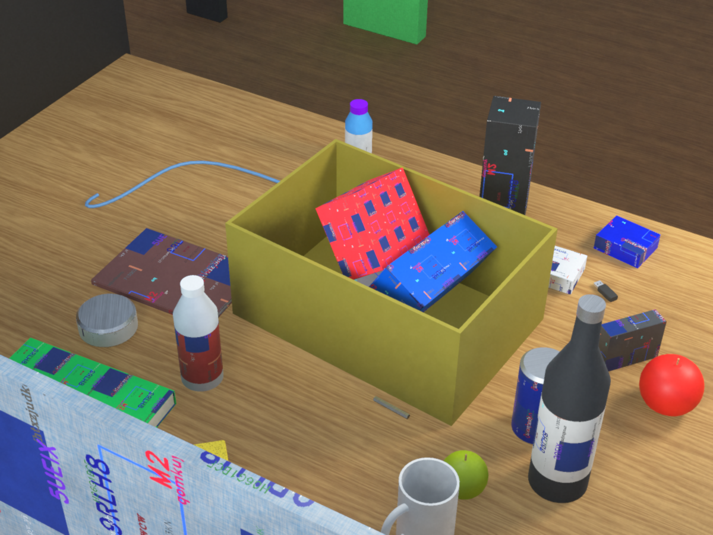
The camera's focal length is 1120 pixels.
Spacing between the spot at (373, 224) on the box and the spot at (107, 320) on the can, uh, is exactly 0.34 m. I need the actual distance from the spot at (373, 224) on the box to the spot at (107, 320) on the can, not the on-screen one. Straight line: 0.34 m.
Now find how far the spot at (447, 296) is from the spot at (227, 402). 0.32 m
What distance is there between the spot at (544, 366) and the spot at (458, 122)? 1.89 m
